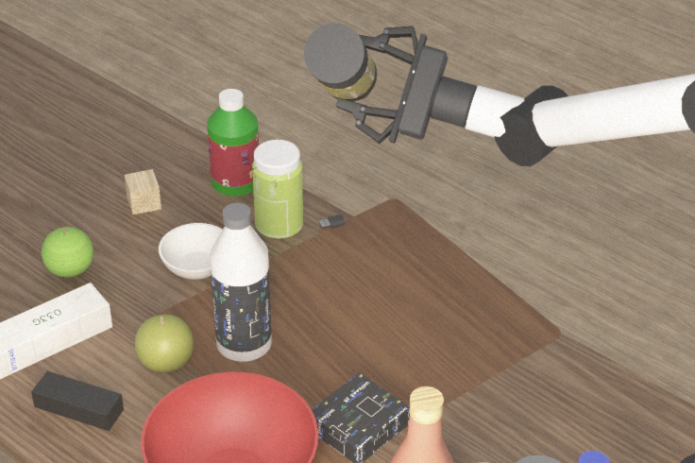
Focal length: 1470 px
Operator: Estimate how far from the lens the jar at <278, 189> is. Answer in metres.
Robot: The jar at <278, 189> is at a depth of 1.77 meters.
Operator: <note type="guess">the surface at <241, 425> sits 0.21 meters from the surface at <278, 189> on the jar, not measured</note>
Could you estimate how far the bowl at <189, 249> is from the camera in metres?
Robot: The bowl at <189, 249> sits 1.81 meters from the camera.
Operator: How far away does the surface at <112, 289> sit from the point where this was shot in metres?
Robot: The distance between the lens and the surface at <112, 289> is 1.76 meters.
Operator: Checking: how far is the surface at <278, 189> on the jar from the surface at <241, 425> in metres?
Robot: A string stretched from the surface at <278, 189> on the jar to the surface at <241, 425> would measure 0.32 meters.
